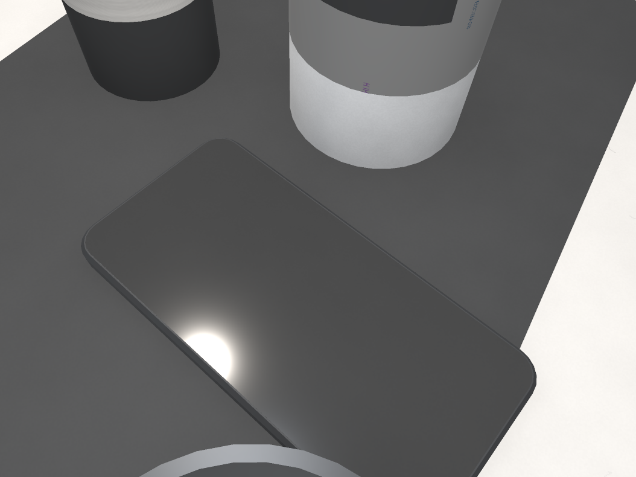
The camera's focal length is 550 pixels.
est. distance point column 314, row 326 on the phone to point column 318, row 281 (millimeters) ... 17
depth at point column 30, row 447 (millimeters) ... 165
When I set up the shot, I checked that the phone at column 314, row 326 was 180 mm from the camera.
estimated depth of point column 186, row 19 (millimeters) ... 220
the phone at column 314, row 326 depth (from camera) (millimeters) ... 180
